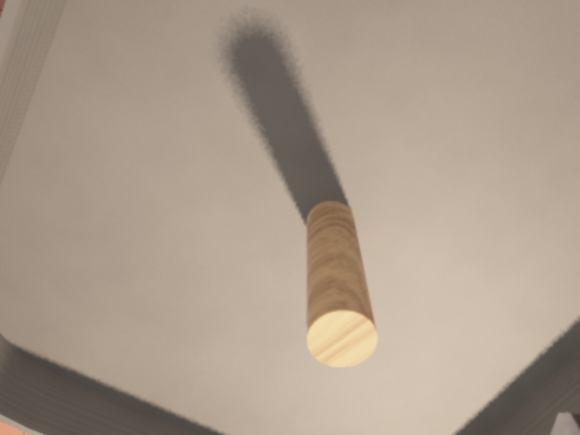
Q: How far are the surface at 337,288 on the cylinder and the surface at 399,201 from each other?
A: Approximately 2.8 inches.
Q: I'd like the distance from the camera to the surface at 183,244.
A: 8.5 inches, roughly.
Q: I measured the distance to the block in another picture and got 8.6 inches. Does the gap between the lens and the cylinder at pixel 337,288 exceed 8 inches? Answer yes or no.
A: No.
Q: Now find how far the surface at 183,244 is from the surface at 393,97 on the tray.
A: About 4 inches.
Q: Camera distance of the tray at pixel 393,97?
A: Its depth is about 7.4 inches.
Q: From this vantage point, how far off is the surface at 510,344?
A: I'd say 9.1 inches.
